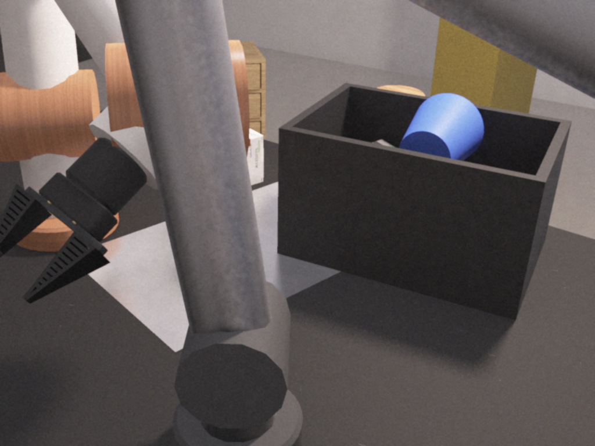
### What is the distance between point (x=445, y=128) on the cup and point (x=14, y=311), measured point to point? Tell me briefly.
The distance is about 52.6 centimetres.

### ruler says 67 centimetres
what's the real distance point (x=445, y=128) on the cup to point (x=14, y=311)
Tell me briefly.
Straight line: 67 centimetres.

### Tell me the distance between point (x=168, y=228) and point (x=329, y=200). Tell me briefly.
It comes to 45.2 centimetres.

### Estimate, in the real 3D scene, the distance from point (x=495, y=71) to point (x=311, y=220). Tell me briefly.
It comes to 250.6 centimetres.

